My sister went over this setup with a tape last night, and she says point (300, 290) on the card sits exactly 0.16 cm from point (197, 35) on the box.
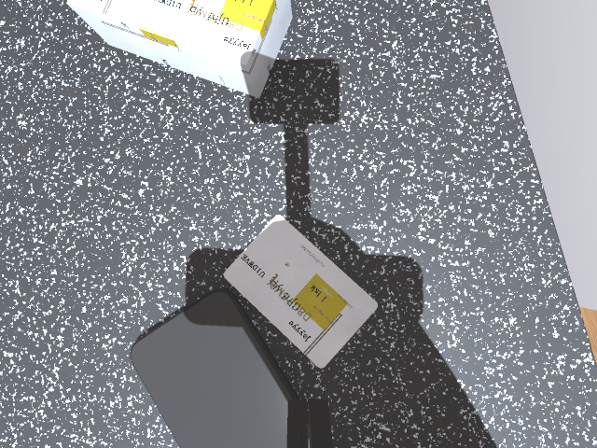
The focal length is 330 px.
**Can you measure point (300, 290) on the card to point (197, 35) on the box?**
About 0.16 m, going by the photo. Is 0.16 cm a typo?

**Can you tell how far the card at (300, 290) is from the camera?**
roughly 0.21 m

